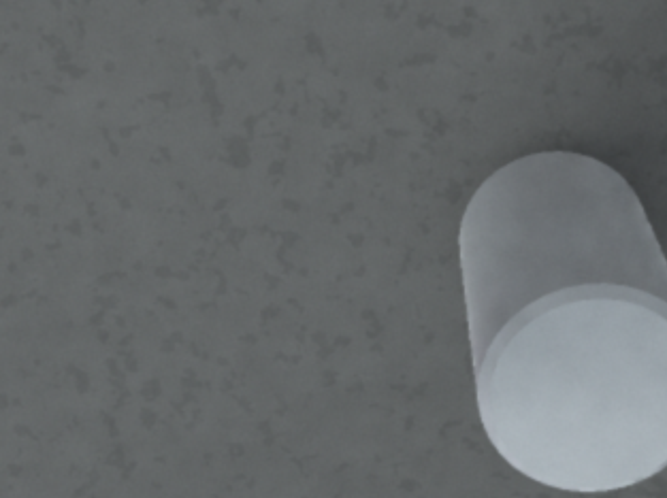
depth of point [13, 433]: approx. 20.7 centimeters
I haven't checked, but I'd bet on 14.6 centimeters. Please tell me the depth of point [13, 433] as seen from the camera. approx. 20.7 centimeters
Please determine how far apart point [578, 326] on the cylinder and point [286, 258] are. approx. 5.5 centimeters
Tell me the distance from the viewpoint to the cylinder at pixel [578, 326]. approx. 15.1 centimeters
